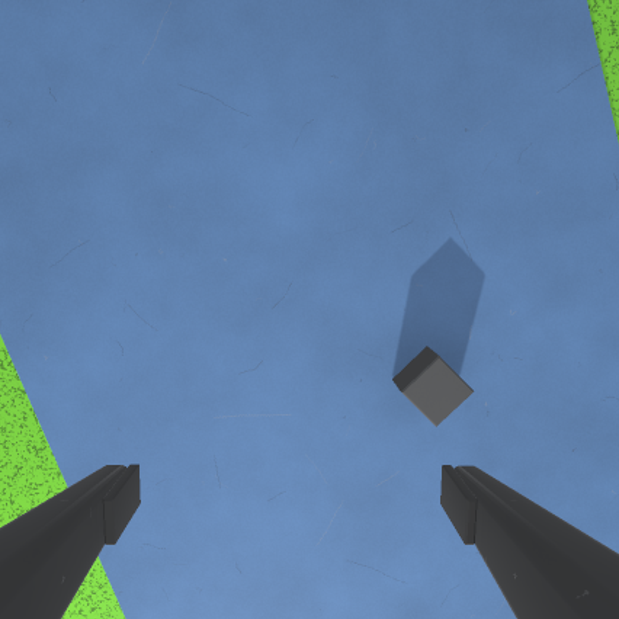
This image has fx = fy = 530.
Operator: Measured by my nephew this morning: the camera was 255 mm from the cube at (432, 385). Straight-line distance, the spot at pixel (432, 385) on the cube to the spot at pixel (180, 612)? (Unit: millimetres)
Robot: 193 mm.
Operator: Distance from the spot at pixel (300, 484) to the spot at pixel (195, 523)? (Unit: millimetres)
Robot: 62 mm.
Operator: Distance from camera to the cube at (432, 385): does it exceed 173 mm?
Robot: Yes.
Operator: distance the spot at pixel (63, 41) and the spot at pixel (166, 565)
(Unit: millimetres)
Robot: 274 mm.
